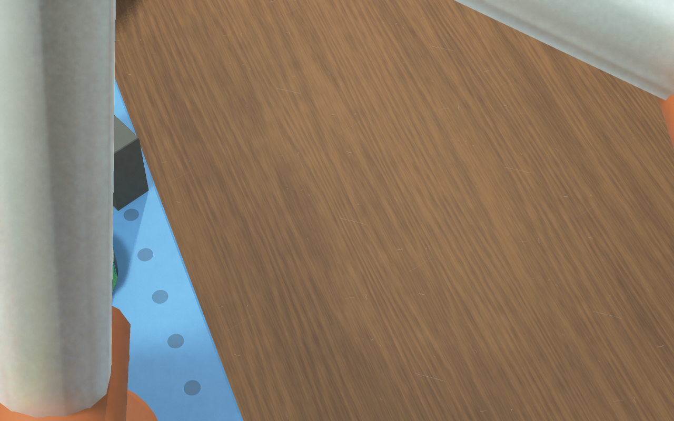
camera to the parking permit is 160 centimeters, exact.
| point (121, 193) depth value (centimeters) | 97.7 |
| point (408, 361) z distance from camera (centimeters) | 159.1 |
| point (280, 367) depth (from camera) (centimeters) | 158.1 |
